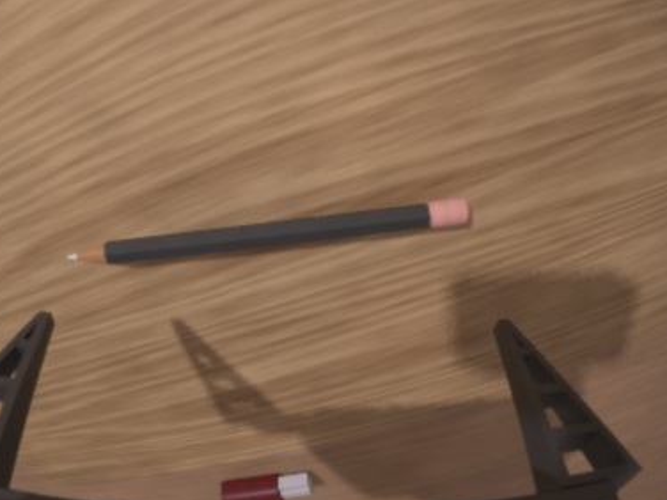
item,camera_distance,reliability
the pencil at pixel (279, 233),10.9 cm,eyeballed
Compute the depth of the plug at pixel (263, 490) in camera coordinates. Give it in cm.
24.7 cm
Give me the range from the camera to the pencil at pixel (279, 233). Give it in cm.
14.2 cm
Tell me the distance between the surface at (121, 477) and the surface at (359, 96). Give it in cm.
23.4 cm
